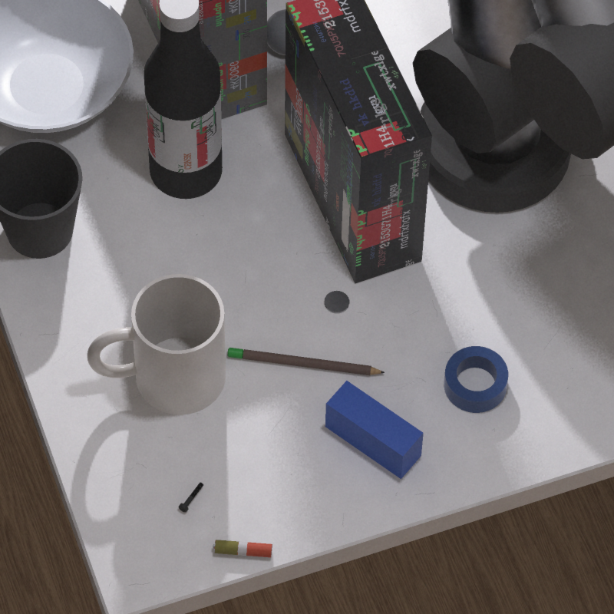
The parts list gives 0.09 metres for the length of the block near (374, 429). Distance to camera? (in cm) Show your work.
Actual size = 9.0 cm (given)
Endpoints: (330, 399), (417, 459)
Apparent size = sqrt((417 - 330)^2 + (459 - 399)^2) = 106 px
Focal length: about 3120 px
Depth = focal length * actual size / apparent size = 3120 * 9.0 / 106 = 264.9 cm
